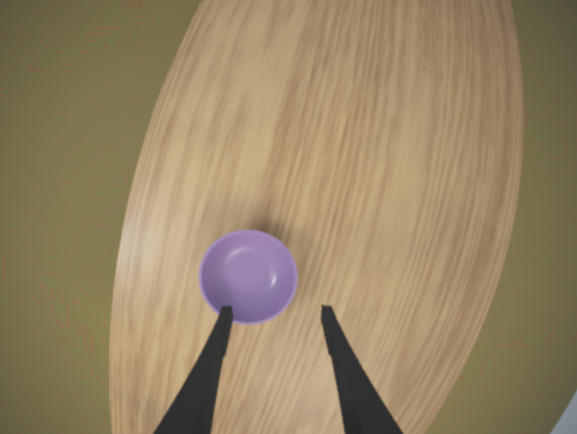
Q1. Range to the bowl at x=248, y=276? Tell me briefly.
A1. The bowl at x=248, y=276 sits 11.8 in from the camera.

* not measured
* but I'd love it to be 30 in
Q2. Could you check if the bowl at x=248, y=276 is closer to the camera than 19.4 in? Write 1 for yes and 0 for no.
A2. 1

